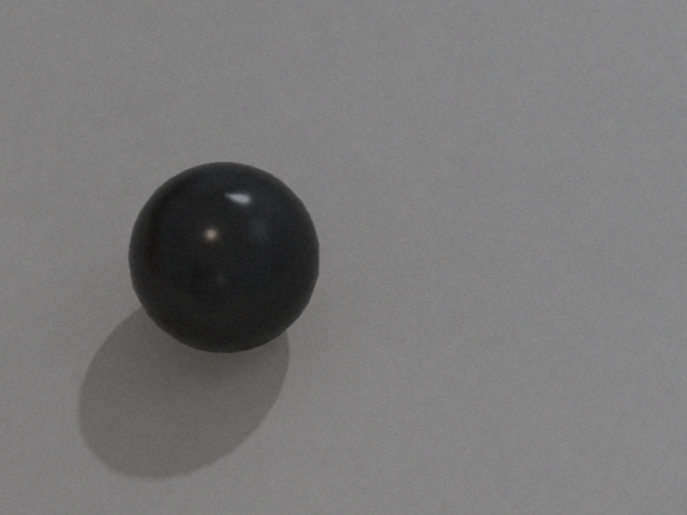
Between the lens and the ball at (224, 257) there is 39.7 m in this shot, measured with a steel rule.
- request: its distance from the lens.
About 39.7 cm, going by the photo. Is 39.7 m a typo?
